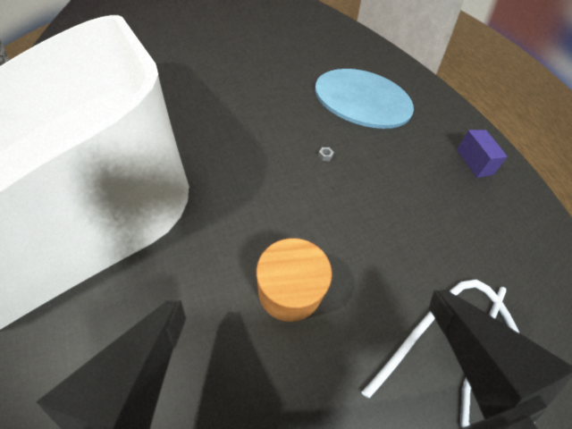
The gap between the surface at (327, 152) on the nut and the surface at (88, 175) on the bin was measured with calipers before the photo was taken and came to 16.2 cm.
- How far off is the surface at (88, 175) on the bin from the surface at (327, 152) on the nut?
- 16.2 cm
